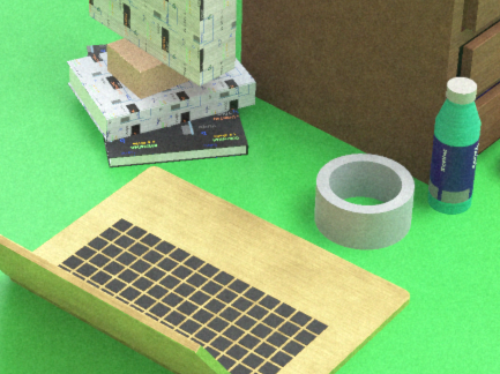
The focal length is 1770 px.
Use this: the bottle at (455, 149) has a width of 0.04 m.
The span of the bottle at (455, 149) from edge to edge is 0.04 m.
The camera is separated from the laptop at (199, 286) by 1.56 m.
